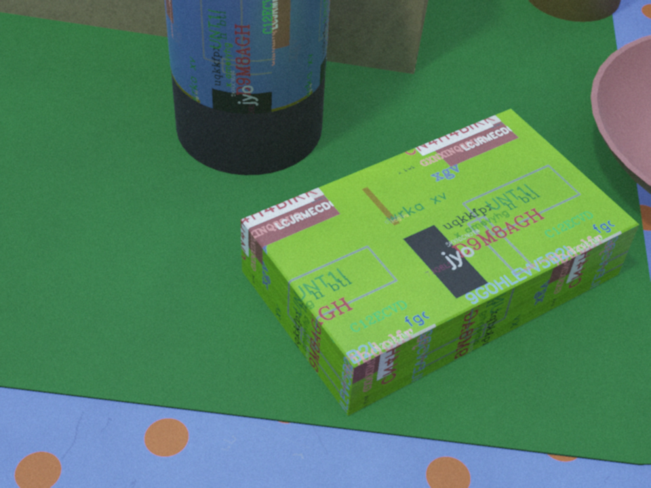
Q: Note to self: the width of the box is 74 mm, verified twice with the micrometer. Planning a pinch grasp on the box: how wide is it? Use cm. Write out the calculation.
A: Physical size: about 7.4 cm (given)
No estimate is needed, so the answer is 7.4 cm.
